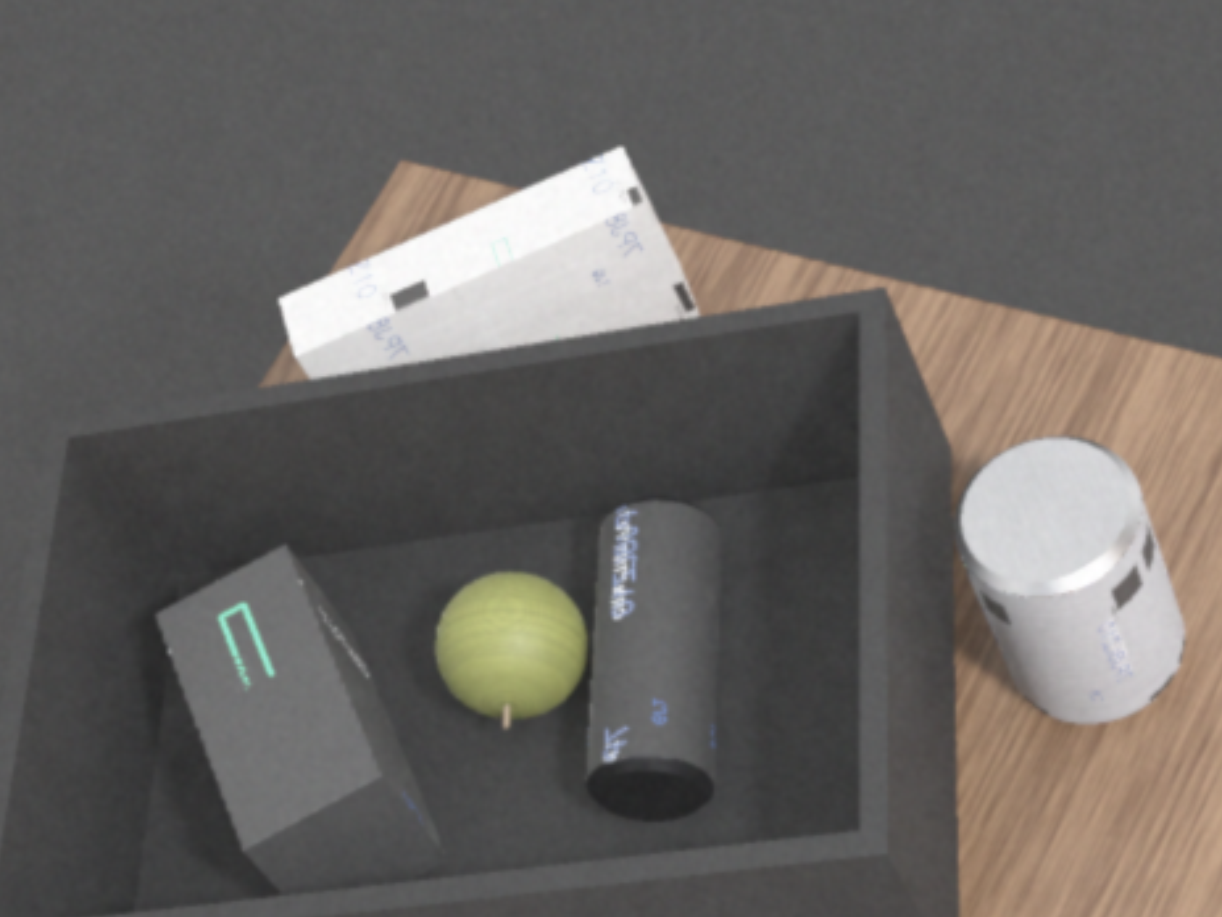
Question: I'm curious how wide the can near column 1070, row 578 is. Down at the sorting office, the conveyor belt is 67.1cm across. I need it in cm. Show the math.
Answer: Distance from the camera ≈ 121.2 cm
Opposite edges: (983, 609), (1158, 551)
Apparent size = √((1158 − 983)² + (609 − 551)²) = 184 px
Focal length ≈ 3120 px
Physical size = distance from the camera × apparent size / focal length = 121.2 × 184 / 3120 = 7.1 cm
